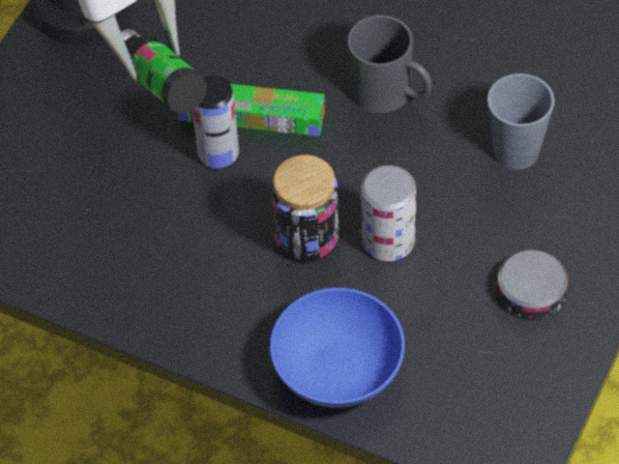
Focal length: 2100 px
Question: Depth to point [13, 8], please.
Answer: around 3.82 m

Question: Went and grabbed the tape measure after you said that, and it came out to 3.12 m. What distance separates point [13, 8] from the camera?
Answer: 3.12 m

